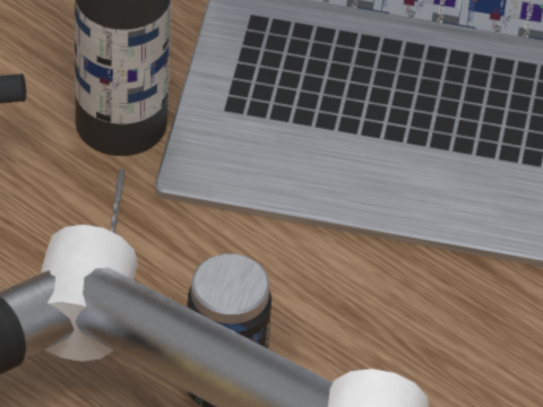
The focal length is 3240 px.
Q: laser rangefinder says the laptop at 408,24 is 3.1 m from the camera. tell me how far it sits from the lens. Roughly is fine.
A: 3.1 m
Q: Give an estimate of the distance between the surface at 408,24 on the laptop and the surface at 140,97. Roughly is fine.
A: 0.3 m
